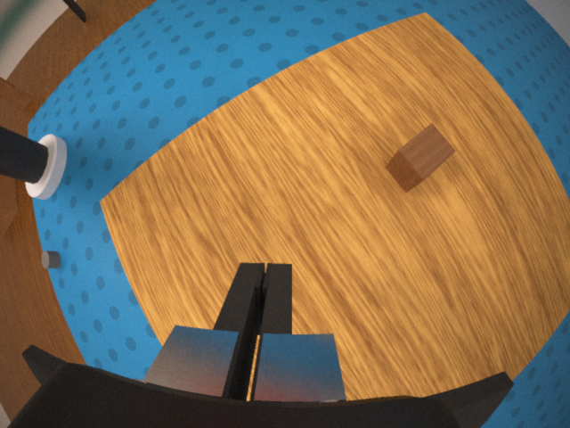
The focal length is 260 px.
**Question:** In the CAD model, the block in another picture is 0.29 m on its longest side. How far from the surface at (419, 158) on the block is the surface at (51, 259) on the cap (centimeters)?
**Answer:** Going straight from the surface at (51, 259) on the cap to the surface at (419, 158) on the block covers 38.3 cm.

